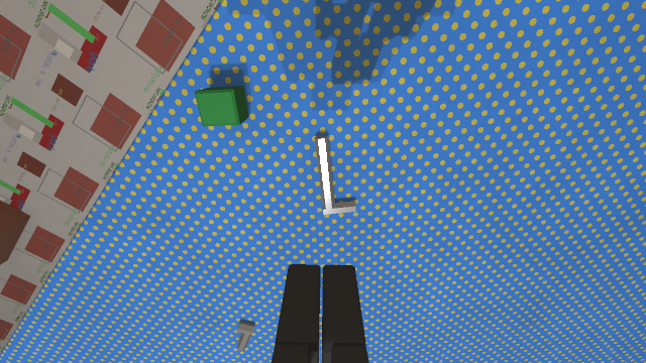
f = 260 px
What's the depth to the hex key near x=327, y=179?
It's about 191 mm away.
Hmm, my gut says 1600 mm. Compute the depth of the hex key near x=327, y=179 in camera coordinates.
Close to 191 mm.
